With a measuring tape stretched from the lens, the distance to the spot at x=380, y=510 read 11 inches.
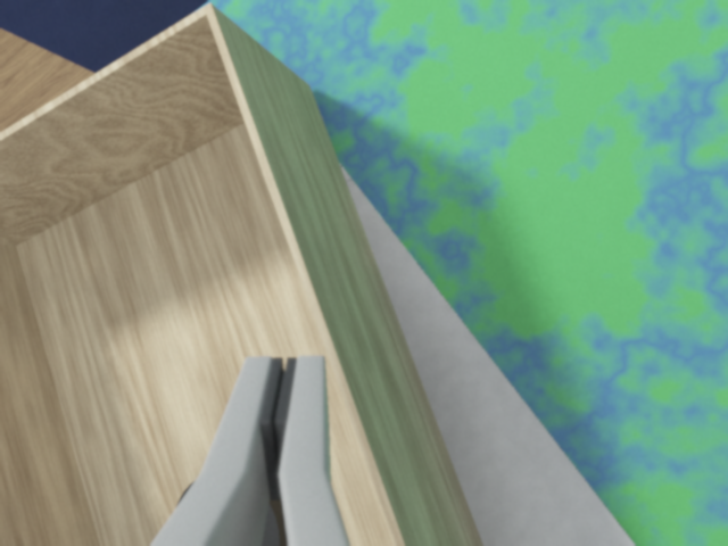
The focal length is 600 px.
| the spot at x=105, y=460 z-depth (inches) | 13 |
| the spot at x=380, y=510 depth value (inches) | 11 |
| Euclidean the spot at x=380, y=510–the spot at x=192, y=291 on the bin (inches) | 5.8 |
